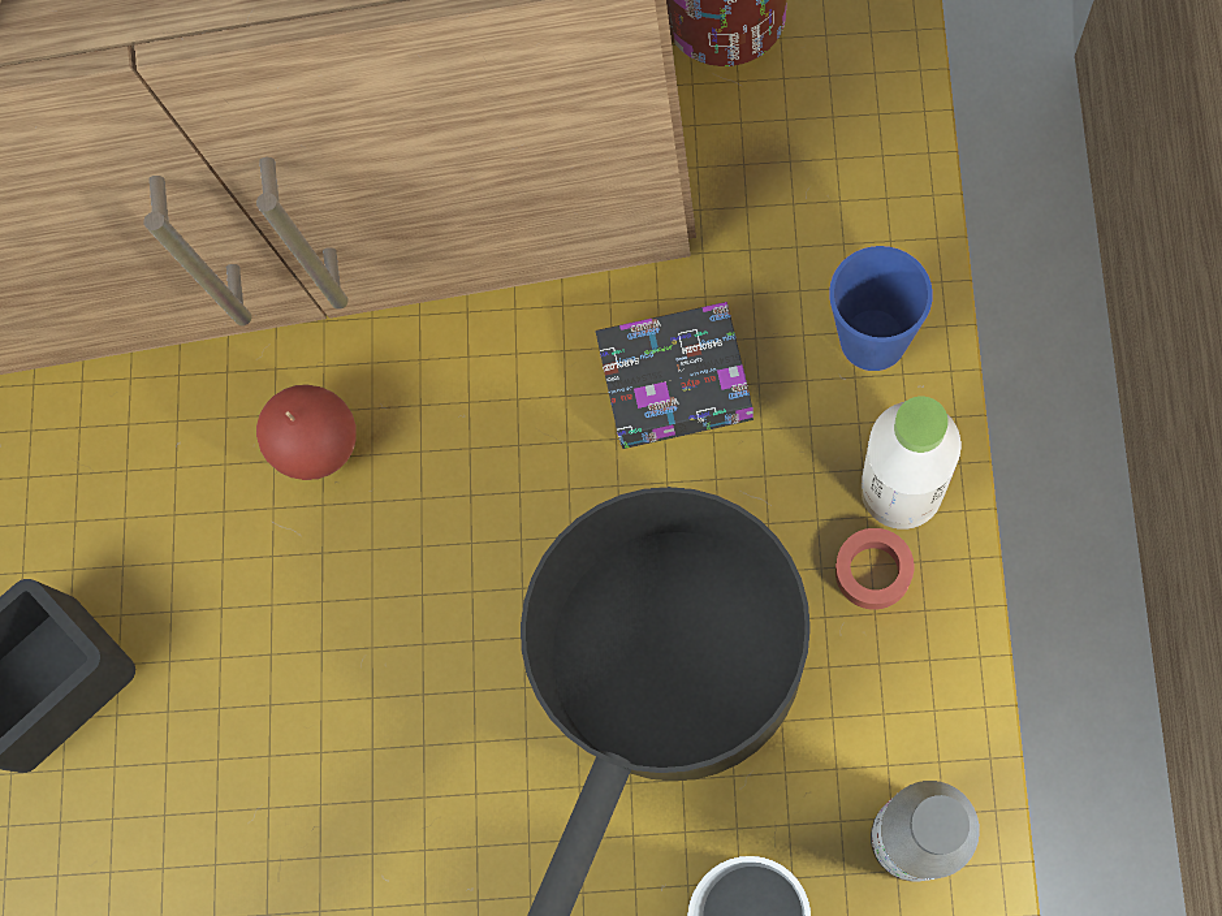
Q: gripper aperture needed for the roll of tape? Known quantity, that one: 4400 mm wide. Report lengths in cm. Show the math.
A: 4400 mm can't be right, so I'll go by the picture.
Distance ≈ 96.5 cm
Endpoints: (836, 569), (912, 569)
Apparent size = 912 - 836 = 76 px
Focal length ≈ 1500 px
True size = distance * apparent size / focal length = 96.5 * 76 / 1500 = 4.9 cm
